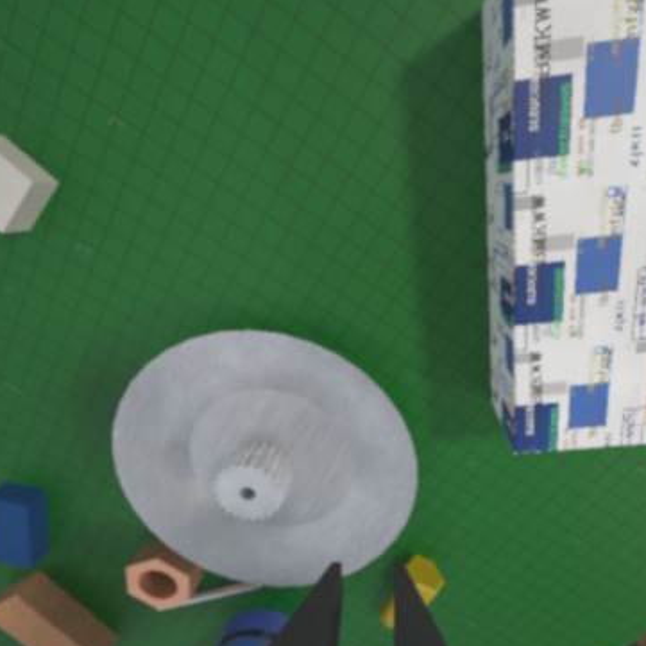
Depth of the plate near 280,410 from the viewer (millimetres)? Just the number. 240
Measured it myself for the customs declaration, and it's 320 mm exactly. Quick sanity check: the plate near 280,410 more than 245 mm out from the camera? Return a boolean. true
